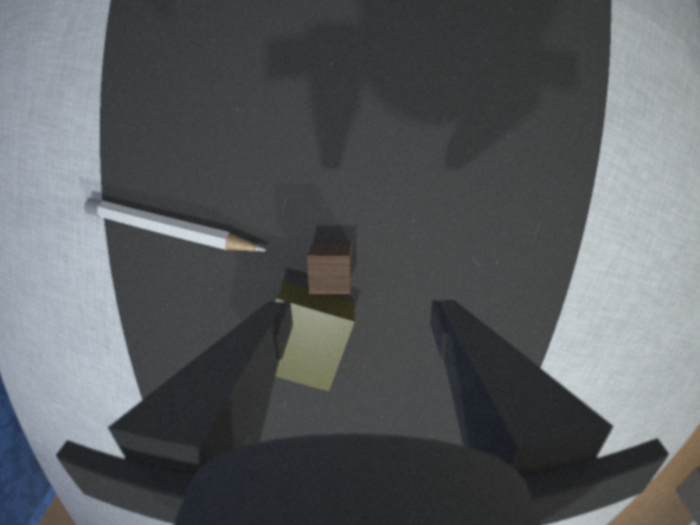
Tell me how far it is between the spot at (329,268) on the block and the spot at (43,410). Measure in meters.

0.405

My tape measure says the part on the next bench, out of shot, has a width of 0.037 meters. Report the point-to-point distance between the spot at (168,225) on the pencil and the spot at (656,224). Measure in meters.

0.325

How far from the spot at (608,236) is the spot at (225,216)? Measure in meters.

0.244

